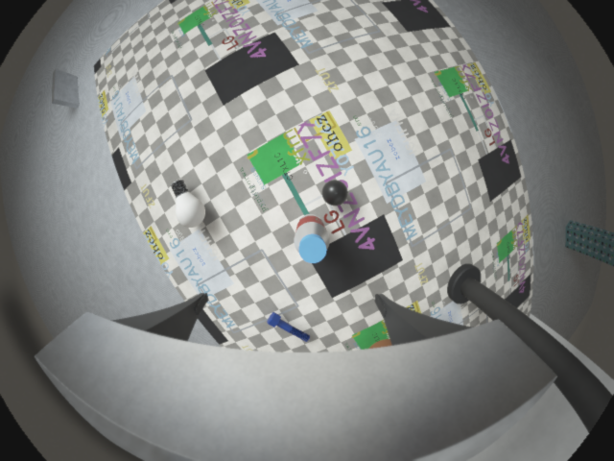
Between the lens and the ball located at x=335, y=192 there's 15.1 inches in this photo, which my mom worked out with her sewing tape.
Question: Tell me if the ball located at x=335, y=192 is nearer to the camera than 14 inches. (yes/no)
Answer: No.

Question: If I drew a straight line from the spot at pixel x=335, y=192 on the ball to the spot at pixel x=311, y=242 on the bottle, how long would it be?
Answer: 5.2 inches.

